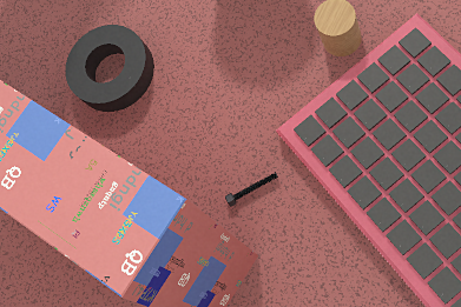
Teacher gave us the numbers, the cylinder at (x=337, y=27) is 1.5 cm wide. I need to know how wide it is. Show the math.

True size = 1.5 cm (given)
Answer: 1.5 cm
